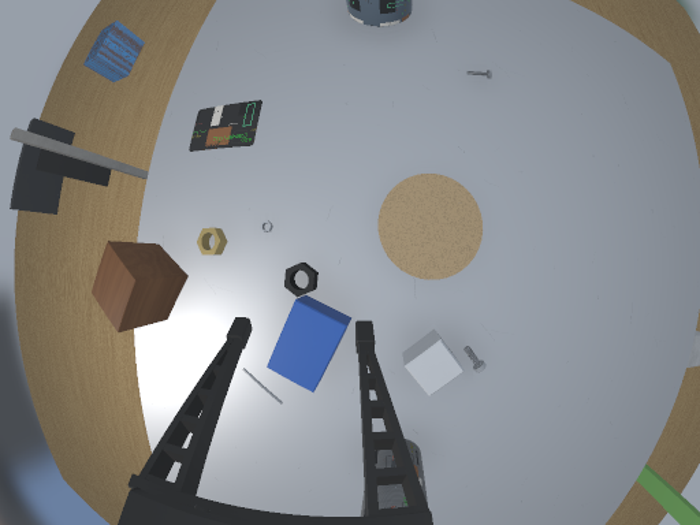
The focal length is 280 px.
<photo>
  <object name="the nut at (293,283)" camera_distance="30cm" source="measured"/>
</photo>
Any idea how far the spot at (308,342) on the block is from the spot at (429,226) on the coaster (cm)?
17.2
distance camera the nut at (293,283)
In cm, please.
30
